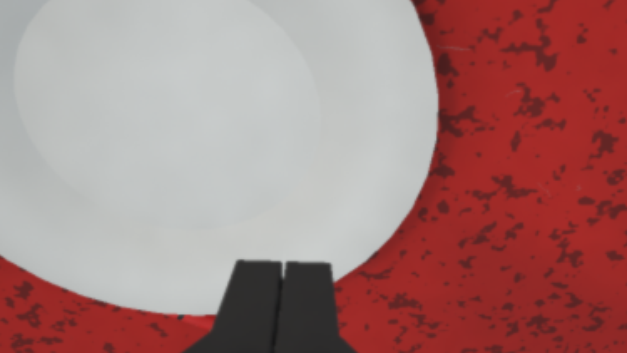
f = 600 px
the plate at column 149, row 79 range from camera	21 centimetres.
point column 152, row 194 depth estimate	24.1 centimetres.
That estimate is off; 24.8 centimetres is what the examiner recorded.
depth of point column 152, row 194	24.8 centimetres.
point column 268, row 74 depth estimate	21.4 centimetres.
